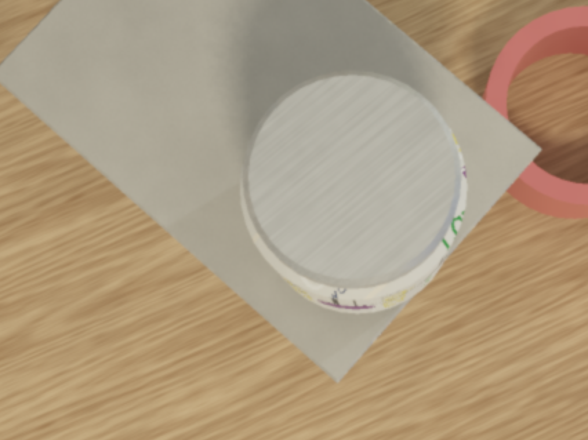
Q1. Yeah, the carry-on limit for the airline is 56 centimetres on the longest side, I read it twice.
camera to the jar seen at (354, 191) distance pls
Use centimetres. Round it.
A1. 37 centimetres

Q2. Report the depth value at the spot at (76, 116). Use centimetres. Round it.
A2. 48 centimetres

